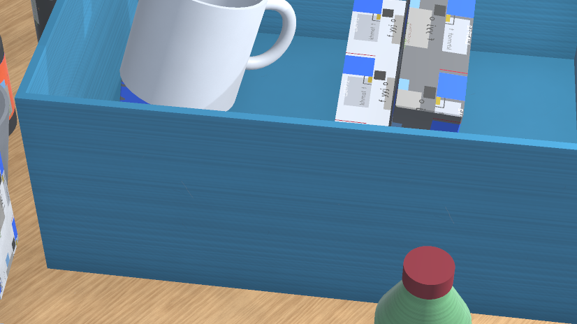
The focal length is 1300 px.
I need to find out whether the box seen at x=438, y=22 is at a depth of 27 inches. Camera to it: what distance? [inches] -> 35.1 inches.
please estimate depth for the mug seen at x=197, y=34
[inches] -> 34.4 inches.
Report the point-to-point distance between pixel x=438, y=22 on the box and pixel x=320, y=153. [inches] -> 5.1 inches.
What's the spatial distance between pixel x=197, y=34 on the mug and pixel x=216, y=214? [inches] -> 5 inches.
